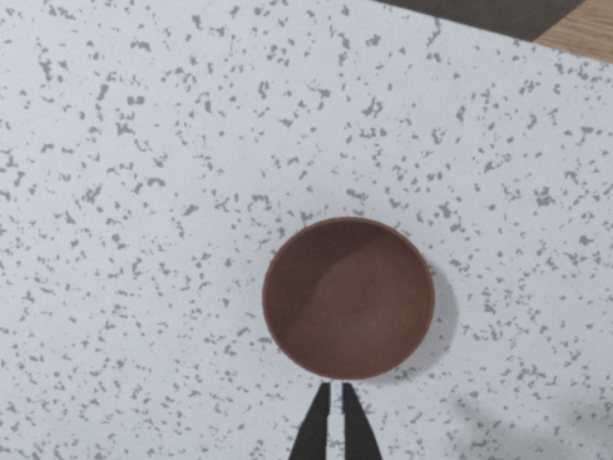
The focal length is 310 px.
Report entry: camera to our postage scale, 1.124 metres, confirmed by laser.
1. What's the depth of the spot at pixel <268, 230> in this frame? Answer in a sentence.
The range from the camera to the spot at pixel <268, 230> is 0.287 metres.
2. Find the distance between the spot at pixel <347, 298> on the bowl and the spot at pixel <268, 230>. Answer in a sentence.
A string stretched from the spot at pixel <347, 298> on the bowl to the spot at pixel <268, 230> would measure 0.095 metres.
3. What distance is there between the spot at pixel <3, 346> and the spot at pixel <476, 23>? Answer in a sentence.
In the real scene, the spot at pixel <3, 346> and the spot at pixel <476, 23> are separated by 0.979 metres, point to point.
